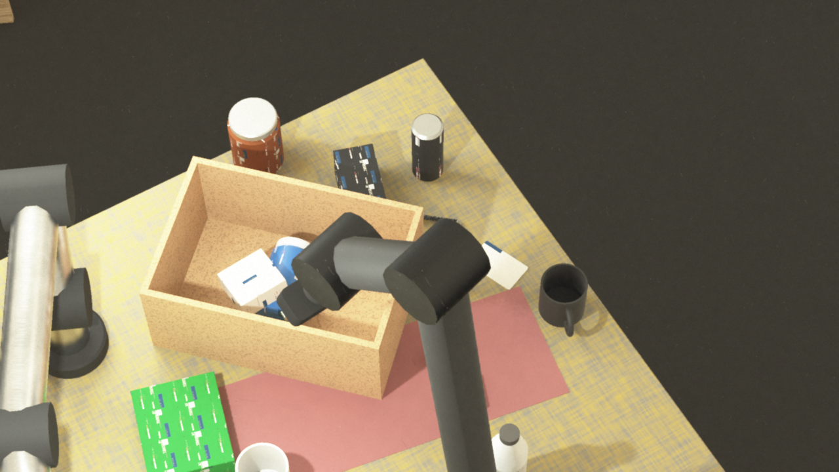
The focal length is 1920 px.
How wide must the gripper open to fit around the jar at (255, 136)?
about 8 centimeters
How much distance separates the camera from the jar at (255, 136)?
about 313 centimeters
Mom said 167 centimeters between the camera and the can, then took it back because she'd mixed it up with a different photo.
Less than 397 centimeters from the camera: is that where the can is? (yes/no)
yes
